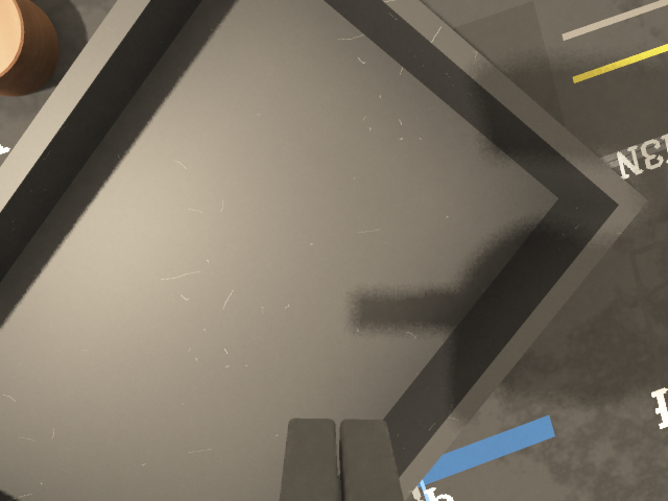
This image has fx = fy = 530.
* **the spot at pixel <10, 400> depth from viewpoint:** 21.7 cm
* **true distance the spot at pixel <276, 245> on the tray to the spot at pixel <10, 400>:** 12.6 cm
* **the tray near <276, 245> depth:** 21.7 cm
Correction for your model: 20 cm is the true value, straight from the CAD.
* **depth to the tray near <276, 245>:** 20 cm
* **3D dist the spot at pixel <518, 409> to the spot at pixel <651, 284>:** 7.6 cm
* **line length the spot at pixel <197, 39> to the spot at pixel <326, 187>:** 6.9 cm
